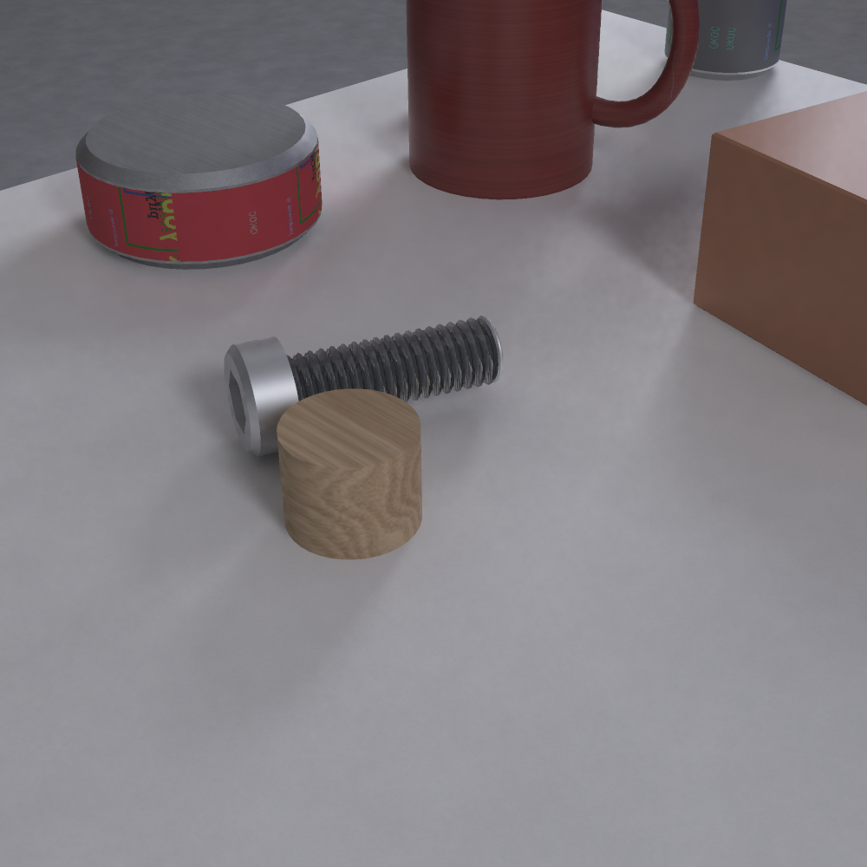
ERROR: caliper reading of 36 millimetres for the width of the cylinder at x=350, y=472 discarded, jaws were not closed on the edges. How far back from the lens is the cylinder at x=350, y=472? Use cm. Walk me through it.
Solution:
Physical span ≈ 3.4 cm
Endpoints: (280, 480), (420, 468)
Apparent span = √((420 - 280)² + (480 - 468)²) = 141 px
Focal length ≈ 1340 px
Depth = focal length × physical span / apparent span = 1340 × 3.4 / 141 = 32.3 cm
